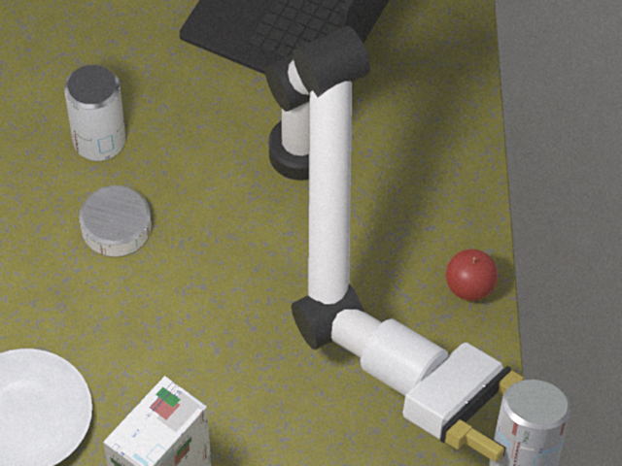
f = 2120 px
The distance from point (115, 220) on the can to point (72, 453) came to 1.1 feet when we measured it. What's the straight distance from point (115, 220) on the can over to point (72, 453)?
1.1 feet
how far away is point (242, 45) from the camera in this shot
10.1 feet
